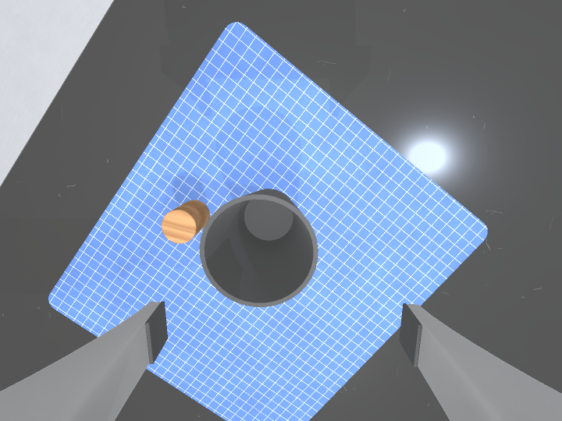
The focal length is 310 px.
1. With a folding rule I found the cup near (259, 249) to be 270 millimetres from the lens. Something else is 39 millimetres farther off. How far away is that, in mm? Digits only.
309
